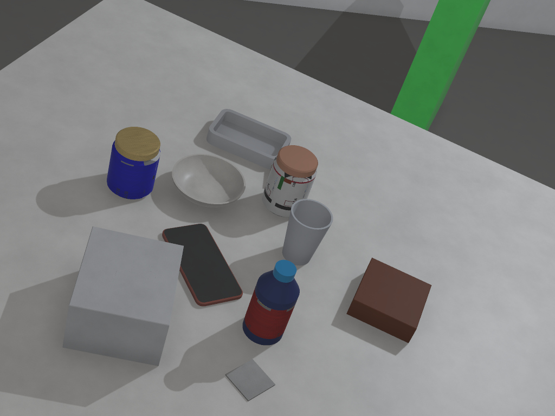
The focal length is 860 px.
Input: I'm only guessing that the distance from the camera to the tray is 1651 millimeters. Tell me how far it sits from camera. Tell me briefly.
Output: 1561 millimeters from the camera.
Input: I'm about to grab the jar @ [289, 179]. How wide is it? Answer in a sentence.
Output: I'd estimate 71 millimeters.
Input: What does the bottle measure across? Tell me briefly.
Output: The bottle: about 60 millimeters.
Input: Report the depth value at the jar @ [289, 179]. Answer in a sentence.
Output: I'd say 1373 millimeters.
